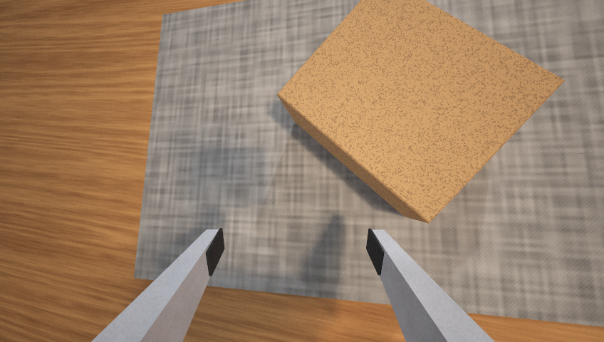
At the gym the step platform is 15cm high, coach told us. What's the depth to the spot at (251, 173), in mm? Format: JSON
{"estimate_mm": 185}
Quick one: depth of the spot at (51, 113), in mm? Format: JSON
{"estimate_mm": 241}
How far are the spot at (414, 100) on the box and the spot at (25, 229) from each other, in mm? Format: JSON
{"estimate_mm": 375}
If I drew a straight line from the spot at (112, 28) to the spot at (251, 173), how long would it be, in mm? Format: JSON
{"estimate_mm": 235}
